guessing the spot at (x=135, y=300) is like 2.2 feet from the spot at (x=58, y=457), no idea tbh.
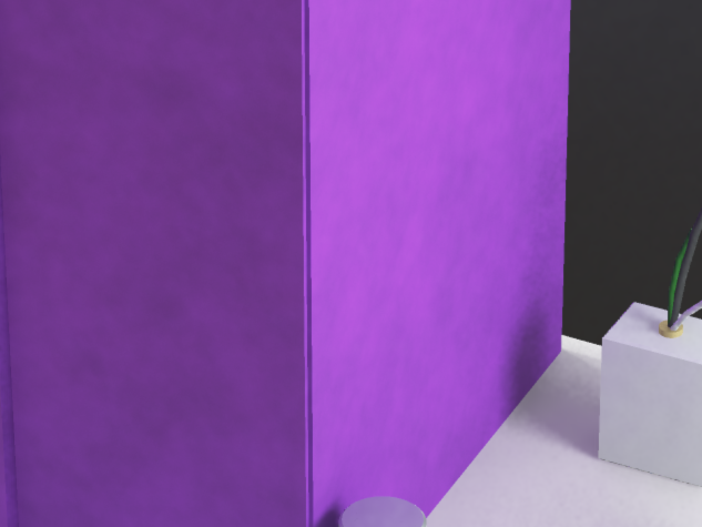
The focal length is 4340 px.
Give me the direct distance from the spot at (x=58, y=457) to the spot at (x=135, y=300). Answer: Around 0.5 feet, point to point.
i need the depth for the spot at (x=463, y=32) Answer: Around 10.1 feet.
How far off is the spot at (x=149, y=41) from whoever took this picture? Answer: Around 9.4 feet.
